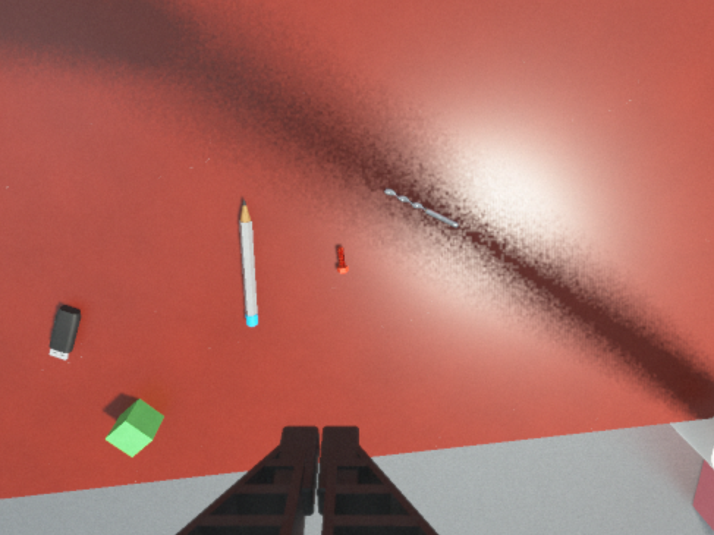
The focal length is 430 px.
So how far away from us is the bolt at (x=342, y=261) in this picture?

34.5 cm.

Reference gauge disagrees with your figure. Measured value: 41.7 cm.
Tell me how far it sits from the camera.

41.7 cm.

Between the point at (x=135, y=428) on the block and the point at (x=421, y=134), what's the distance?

41.3 cm.

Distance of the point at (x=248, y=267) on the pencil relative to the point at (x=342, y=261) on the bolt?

9 cm.

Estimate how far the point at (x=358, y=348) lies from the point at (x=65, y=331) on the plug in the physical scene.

29.8 cm.

